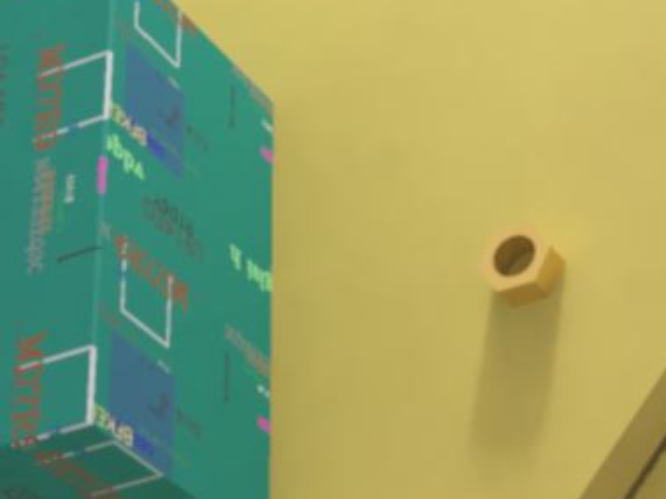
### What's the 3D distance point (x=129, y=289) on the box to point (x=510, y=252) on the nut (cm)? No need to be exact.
I get 9 centimeters.

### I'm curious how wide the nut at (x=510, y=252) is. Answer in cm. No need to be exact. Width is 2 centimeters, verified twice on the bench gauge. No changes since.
Using the given value, 2 centimeters.

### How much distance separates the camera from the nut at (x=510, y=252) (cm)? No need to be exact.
Depth: 53 centimeters.

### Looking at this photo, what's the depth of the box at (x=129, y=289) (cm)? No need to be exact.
That's 50 centimeters.

